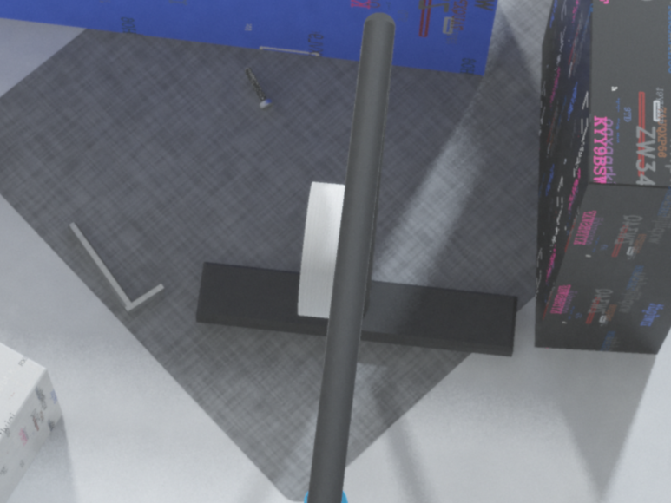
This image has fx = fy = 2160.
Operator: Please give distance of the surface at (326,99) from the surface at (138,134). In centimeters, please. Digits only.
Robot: 10.1
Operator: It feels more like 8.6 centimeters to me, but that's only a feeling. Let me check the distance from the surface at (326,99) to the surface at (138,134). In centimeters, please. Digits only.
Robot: 10.1
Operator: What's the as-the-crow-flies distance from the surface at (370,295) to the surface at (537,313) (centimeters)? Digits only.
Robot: 8.5
